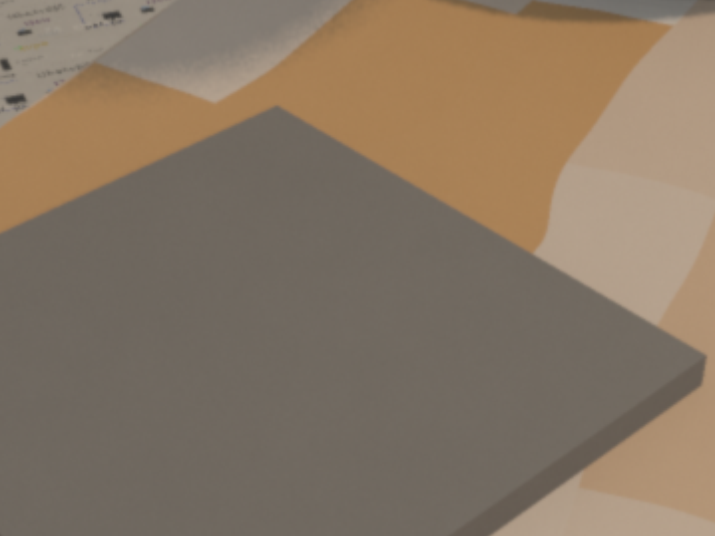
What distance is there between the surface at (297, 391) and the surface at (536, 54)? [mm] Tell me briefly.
About 99 millimetres, straight-line.
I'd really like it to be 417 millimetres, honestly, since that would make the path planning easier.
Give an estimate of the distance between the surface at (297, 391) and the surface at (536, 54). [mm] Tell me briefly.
About 99 millimetres.
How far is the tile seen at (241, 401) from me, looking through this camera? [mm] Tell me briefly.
197 millimetres or so.
